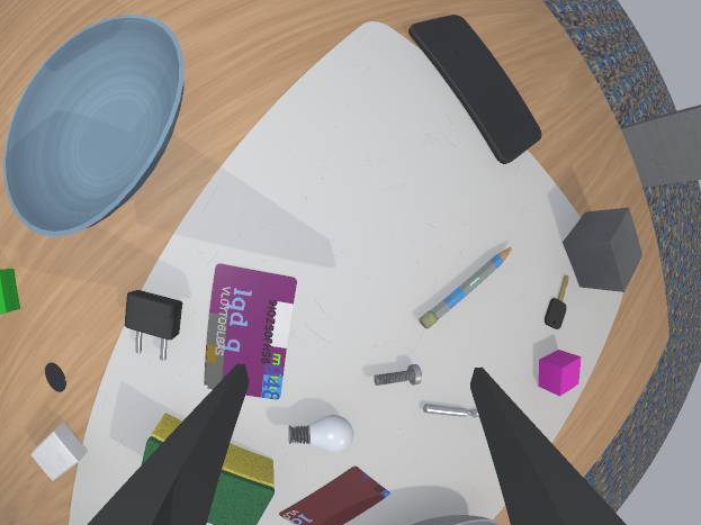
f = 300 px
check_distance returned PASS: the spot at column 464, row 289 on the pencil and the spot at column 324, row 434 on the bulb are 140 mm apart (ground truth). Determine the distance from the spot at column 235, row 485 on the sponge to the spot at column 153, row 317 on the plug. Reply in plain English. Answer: It comes to 116 mm.
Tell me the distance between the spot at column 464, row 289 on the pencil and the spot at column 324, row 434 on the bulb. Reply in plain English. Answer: Straight line: 140 mm.
